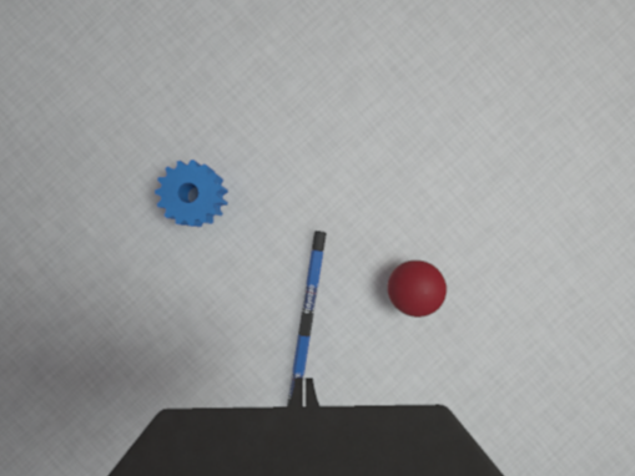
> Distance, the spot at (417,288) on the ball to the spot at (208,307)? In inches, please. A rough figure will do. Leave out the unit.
5
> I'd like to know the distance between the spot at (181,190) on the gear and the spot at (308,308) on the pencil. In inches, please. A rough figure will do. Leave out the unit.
4
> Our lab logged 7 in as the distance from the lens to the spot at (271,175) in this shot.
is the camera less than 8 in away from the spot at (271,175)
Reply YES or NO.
YES
